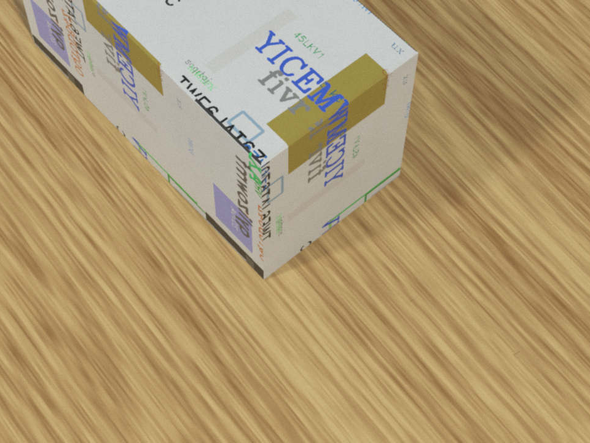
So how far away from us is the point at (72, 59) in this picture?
43.4 cm

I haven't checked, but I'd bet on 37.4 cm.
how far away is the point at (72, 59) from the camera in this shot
43.4 cm

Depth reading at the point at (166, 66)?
36.8 cm

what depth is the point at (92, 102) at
44.6 cm

